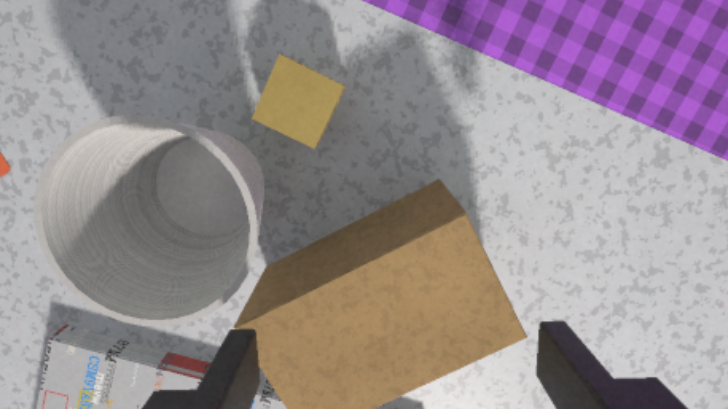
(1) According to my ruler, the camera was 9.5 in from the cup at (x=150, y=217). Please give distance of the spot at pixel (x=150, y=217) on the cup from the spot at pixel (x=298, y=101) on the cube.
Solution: 3.9 in.
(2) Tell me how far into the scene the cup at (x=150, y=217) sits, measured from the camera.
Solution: 9.5 in.
